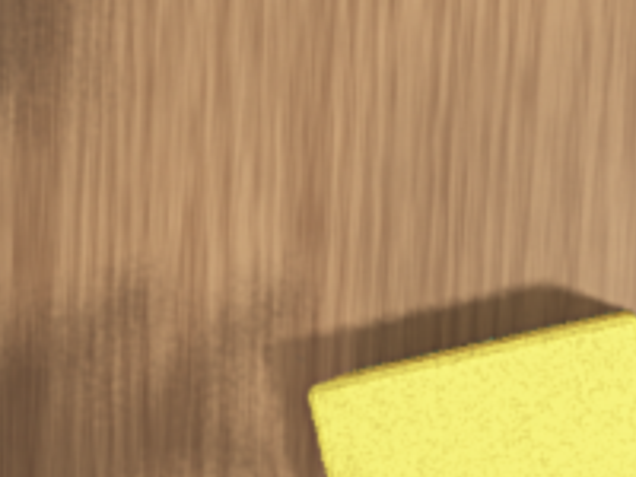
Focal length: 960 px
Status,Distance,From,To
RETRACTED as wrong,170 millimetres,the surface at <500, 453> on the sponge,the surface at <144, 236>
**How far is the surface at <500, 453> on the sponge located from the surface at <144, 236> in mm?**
132 millimetres

